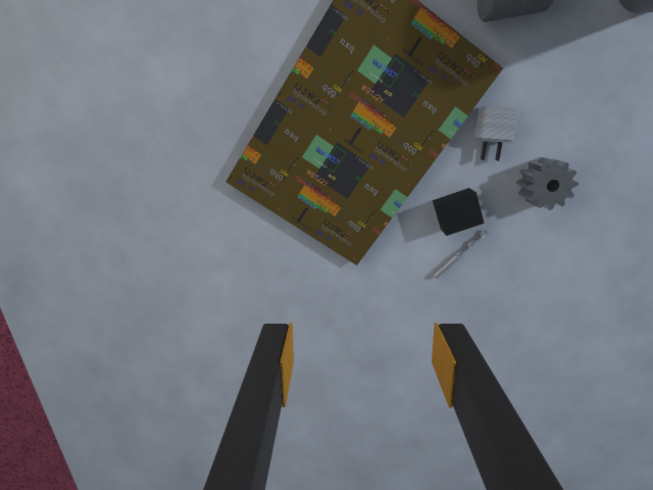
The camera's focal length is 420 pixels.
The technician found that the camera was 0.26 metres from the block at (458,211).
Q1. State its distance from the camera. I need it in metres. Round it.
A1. 0.26 metres.

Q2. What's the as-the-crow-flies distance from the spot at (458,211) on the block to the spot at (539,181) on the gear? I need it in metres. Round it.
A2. Straight line: 0.05 metres.

